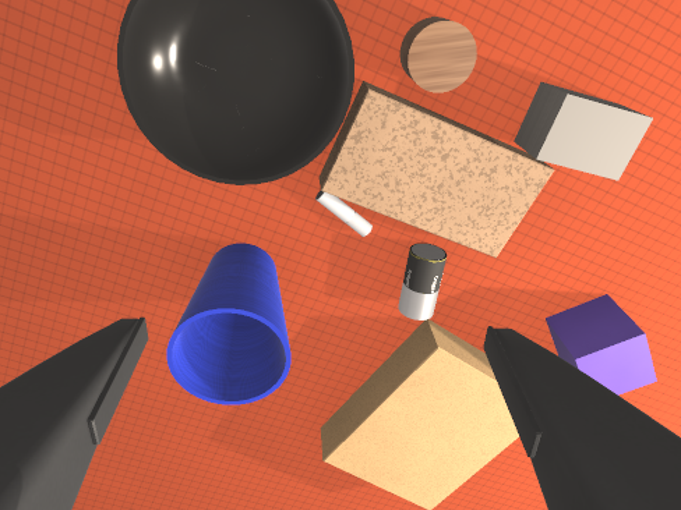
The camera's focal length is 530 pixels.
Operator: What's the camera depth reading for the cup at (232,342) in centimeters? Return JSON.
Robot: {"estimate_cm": 35.4}
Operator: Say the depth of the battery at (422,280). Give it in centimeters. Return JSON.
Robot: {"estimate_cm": 36.9}
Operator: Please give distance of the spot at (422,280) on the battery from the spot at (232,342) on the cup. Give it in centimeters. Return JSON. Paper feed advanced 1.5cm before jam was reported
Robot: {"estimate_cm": 13.7}
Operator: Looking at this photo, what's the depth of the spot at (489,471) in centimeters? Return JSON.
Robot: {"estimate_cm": 51.1}
